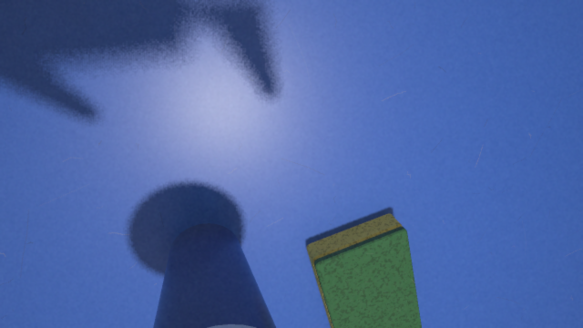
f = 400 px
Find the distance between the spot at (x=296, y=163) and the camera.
28.2 cm
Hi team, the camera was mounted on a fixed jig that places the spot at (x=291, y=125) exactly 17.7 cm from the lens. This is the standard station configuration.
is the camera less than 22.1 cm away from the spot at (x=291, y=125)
yes
